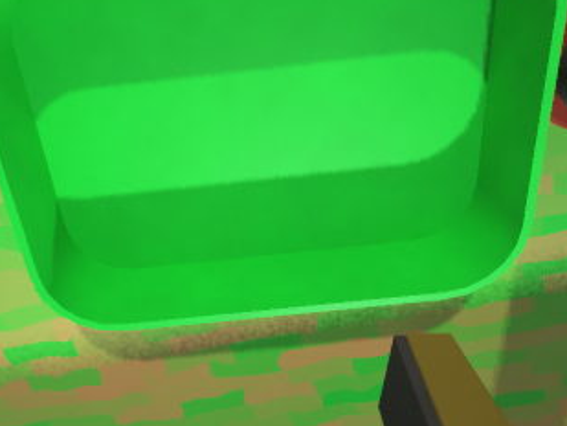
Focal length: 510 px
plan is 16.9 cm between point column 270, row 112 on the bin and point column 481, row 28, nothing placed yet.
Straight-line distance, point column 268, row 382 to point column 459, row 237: 21.2 cm.
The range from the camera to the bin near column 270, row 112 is 34.3 cm.
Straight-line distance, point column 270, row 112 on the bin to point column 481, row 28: 14.5 cm.
